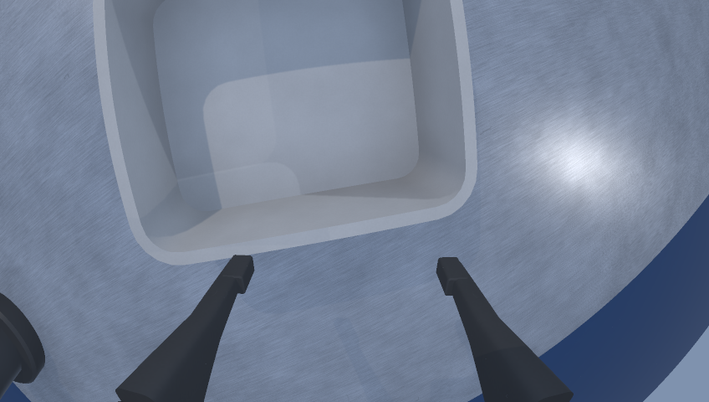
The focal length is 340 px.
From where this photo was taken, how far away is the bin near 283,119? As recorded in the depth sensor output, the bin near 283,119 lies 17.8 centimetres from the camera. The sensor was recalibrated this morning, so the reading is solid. 17.8 centimetres
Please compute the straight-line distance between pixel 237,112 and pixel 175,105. 3.6 centimetres
